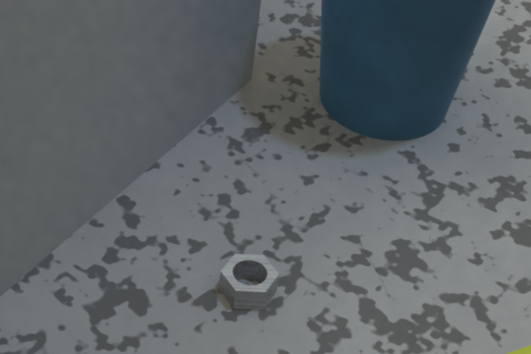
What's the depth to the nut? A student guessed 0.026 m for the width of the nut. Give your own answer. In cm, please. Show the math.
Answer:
Real span ≈ 1.8 cm
Edges: (219, 280), (277, 283)
Apparent span = √((277 − 219)² + (283 − 280)²) = 58 px
Focal length ≈ 1180 px
Depth = focal length × real span ÷ apparent span = 1180 × 1.8 ÷ 58 = 36.6 cm
